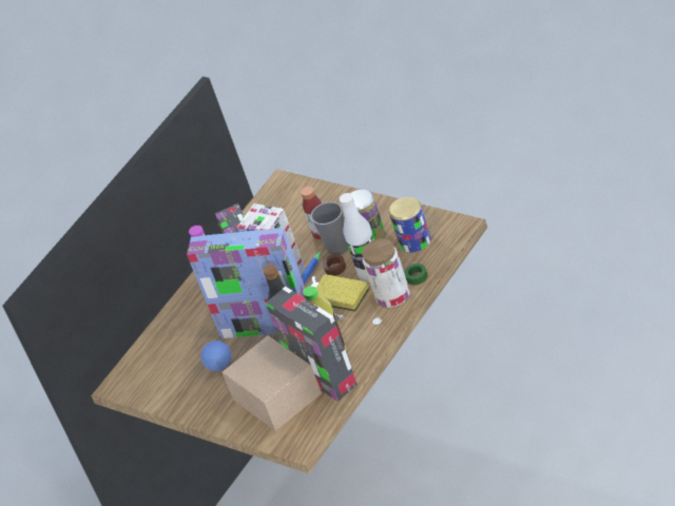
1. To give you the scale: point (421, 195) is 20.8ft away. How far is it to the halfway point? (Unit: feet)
10.4
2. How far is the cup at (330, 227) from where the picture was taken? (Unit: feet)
16.4
